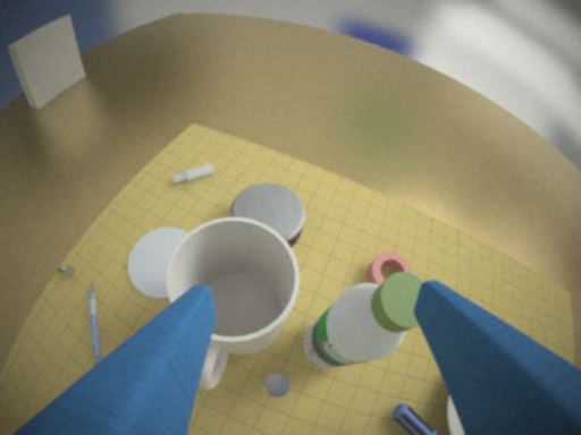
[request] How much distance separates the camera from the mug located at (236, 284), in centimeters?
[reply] Relative to the camera, the mug located at (236, 284) sits at a depth of 26.1 centimetres.
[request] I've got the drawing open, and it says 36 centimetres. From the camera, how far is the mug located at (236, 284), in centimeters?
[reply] The camera is separated from the mug located at (236, 284) by 36 centimetres.
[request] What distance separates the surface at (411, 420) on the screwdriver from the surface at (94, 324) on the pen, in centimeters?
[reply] The distance from the surface at (411, 420) on the screwdriver to the surface at (94, 324) on the pen is 46.9 centimetres.
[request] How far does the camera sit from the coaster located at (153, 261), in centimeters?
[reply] The depth of the coaster located at (153, 261) is 36.1 centimetres.
